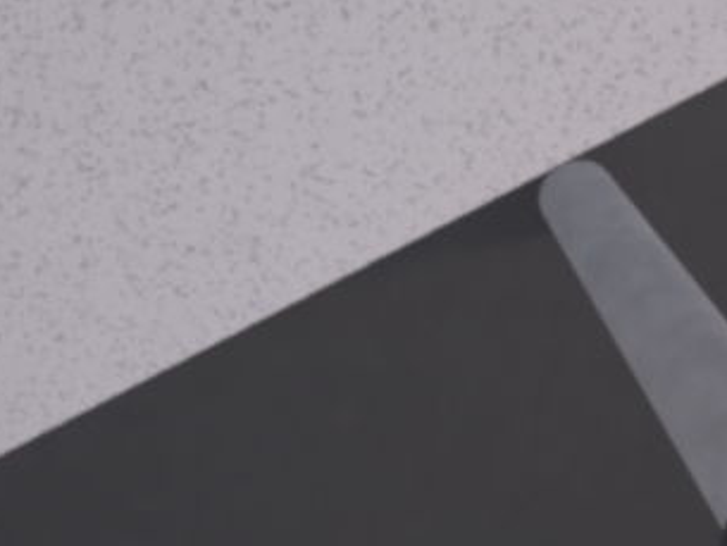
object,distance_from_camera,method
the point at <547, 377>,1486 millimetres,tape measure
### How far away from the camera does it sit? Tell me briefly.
No need to estimate: it's 1486 millimetres.

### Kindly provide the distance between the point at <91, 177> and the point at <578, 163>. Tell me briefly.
1037 millimetres

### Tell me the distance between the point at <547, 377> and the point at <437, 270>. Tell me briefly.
245 millimetres

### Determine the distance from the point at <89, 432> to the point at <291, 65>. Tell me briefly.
It comes to 1229 millimetres.

